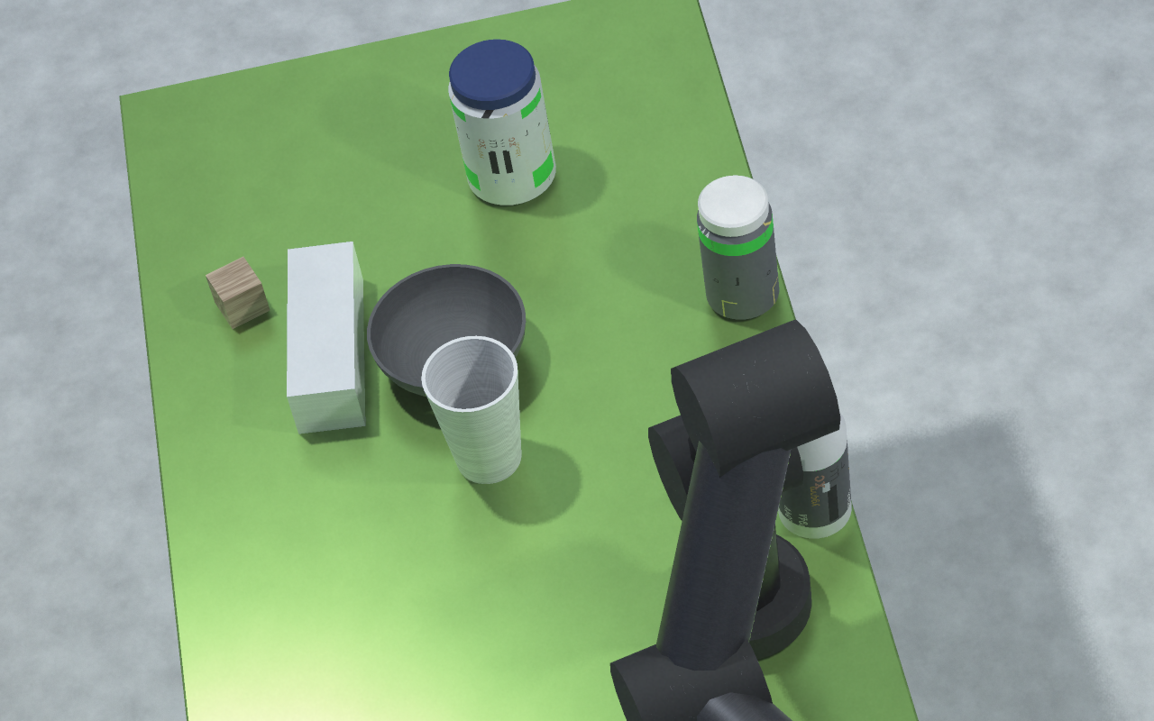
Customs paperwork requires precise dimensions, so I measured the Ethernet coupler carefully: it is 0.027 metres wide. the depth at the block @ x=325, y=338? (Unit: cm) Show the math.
Physical span ≈ 6.3 cm
Edge pixels: (287, 337), (363, 337)
Apparent span = 363 - 287 = 76 px
Focal length ≈ 2810 px
Depth = focal length · physical span / apparent span = 2810 · 6.3 / 76 = 232.9 cm
